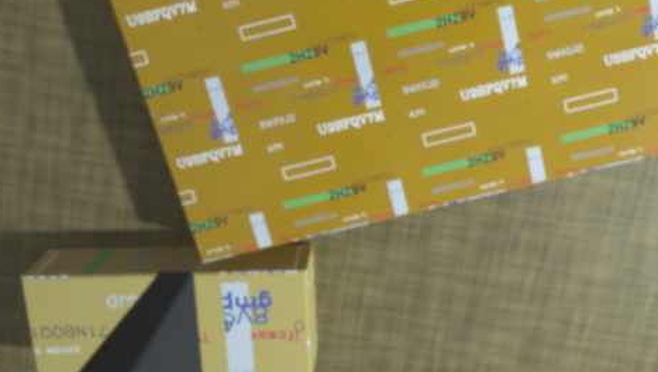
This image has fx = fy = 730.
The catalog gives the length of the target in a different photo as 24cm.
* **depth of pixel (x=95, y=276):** 28.8cm.
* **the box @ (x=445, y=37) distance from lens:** 24.9cm.
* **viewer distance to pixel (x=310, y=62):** 25.5cm.
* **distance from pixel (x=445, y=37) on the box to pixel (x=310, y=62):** 4.8cm.
